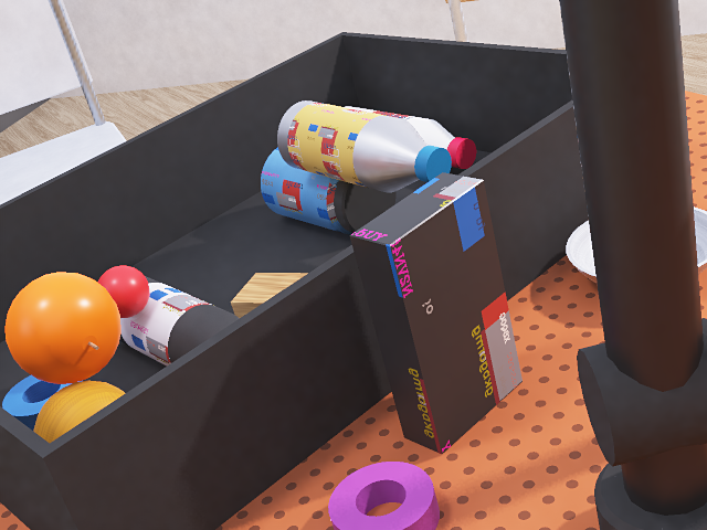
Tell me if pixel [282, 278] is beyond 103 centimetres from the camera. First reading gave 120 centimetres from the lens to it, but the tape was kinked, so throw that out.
No.

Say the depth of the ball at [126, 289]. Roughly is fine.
81 centimetres.

